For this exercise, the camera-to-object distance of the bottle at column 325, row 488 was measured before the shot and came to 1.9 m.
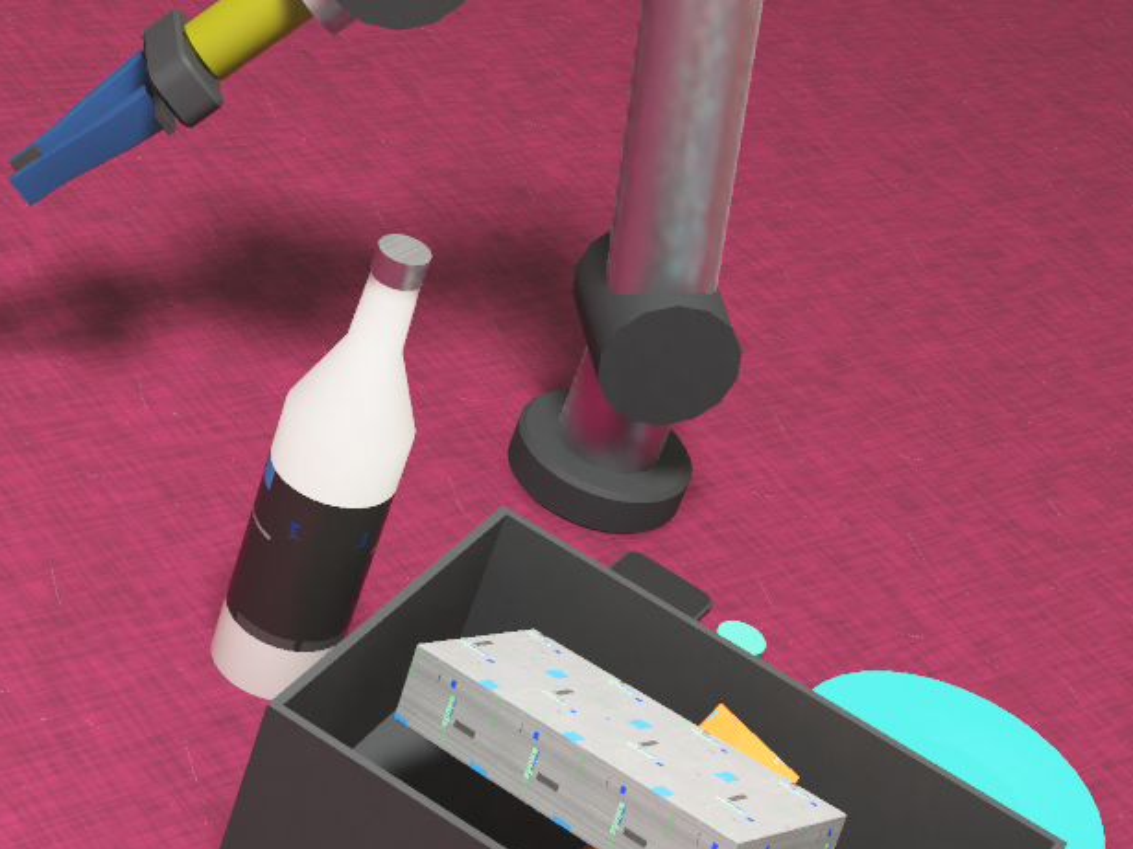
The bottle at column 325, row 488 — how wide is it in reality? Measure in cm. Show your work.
Distance from the camera: about 190.0 cm (from the question)
Endpoints: (272, 445), (396, 487)
Size in pixels = sqrt((396 - 272)^2 + (487 - 445)^2) = 131 px
Focal length: about 2630 px
Physical size = distance from the camera * size in pixels / focal length = 190.0 * 131 / 2630 = 9.5 cm
